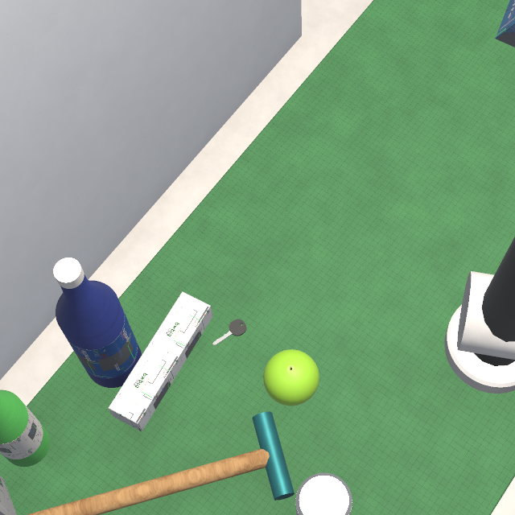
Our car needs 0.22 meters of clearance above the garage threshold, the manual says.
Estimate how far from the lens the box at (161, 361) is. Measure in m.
1.36 meters
